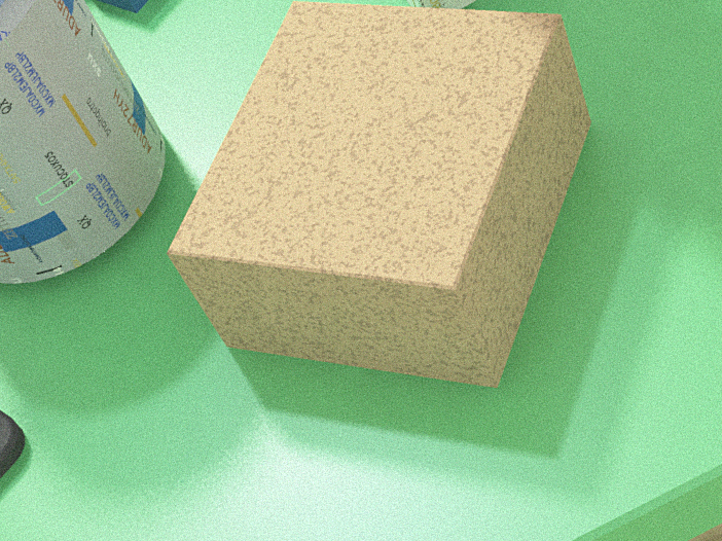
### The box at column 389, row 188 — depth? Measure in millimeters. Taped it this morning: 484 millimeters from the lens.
484 millimeters

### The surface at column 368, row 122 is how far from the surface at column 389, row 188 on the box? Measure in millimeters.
~29 millimeters

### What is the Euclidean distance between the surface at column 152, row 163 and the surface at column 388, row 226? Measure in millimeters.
~135 millimeters

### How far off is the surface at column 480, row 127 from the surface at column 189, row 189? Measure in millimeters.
~139 millimeters

